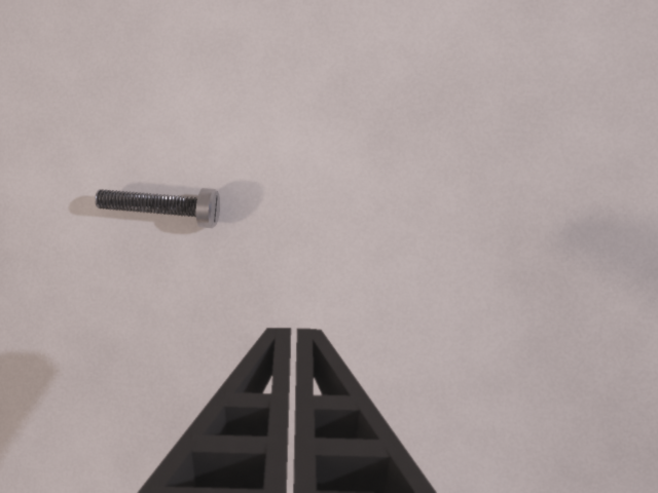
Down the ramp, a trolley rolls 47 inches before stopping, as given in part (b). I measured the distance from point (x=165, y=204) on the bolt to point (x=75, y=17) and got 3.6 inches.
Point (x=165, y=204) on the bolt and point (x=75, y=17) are 3.6 inches apart.
